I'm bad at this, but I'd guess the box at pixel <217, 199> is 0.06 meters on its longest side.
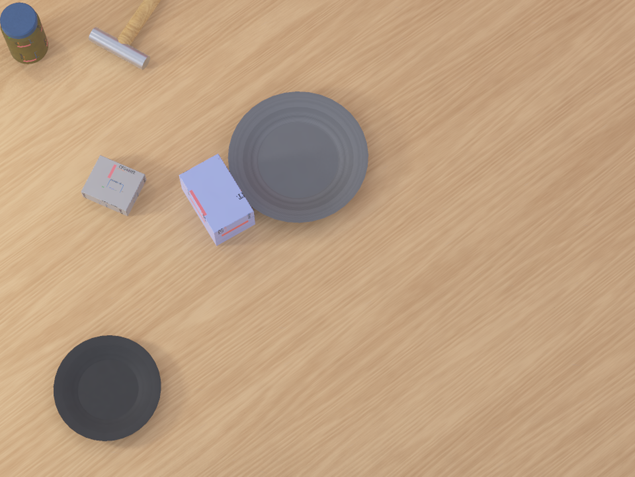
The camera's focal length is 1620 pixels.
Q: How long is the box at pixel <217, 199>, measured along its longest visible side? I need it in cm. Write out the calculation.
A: Distance ≈ 267.9 cm
Endpoints: (197, 165), (237, 233)
Span in pixels = √((237 − 197)² + (233 − 165)²) = 79 px
True span = distance × span in pixels / focal length = 267.9 × 79 / 1620 = 13.1 cm
